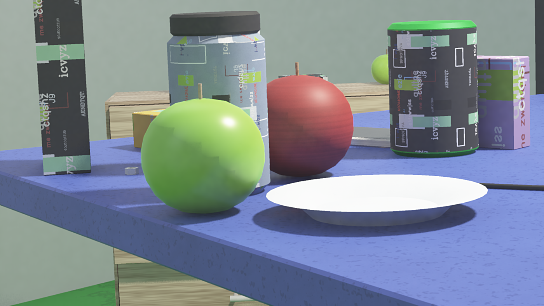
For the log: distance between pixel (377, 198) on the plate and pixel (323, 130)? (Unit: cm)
11.1cm

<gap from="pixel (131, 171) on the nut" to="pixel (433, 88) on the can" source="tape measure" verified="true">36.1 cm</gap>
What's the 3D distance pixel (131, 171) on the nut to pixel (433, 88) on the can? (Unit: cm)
36.1cm

